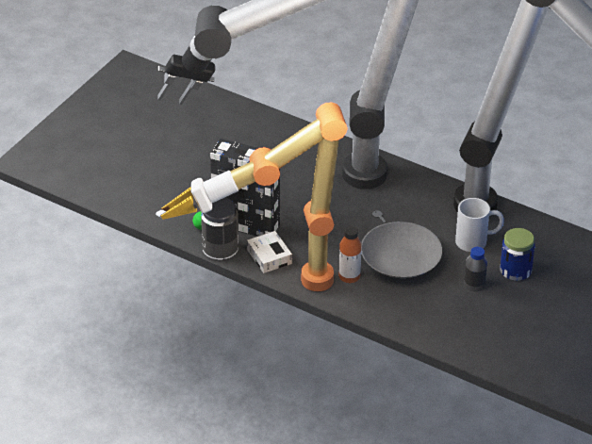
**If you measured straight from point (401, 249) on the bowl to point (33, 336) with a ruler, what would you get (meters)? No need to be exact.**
1.3 m

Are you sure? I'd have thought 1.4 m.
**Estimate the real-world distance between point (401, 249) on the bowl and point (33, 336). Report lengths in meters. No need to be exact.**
1.3 m

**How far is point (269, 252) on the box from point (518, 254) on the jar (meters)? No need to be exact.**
0.6 m

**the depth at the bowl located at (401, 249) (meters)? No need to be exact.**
4.4 m

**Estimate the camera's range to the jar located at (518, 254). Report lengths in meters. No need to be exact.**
4.3 m

